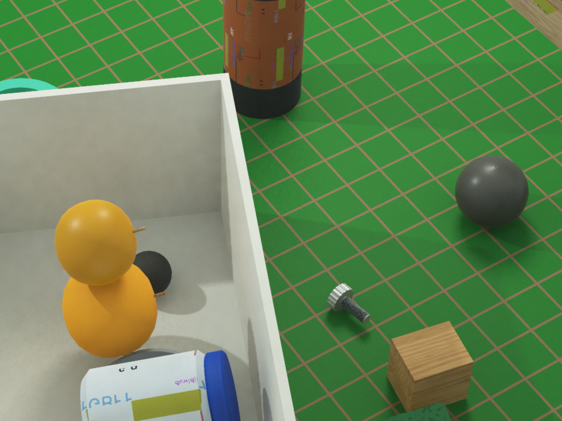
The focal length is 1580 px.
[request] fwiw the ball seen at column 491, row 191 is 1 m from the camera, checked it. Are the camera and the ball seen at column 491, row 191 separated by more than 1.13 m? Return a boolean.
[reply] False
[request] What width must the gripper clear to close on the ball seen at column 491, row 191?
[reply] Approximately 0.05 m
